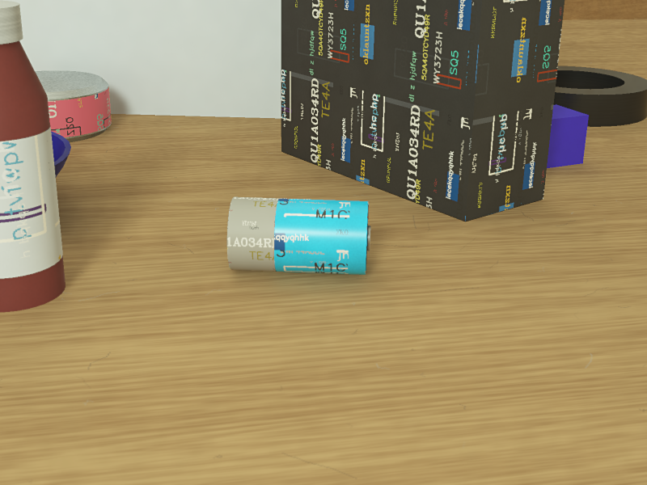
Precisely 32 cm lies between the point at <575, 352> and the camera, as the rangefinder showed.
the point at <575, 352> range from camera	32 cm
